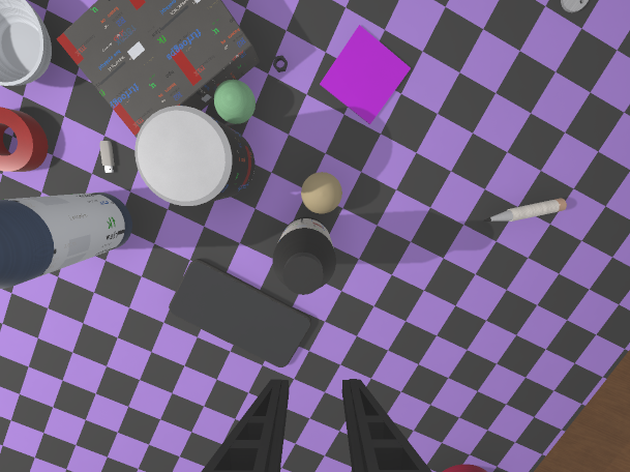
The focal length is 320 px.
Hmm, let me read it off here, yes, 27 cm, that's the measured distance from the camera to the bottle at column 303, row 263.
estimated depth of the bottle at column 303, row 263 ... 27 cm
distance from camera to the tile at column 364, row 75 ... 38 cm
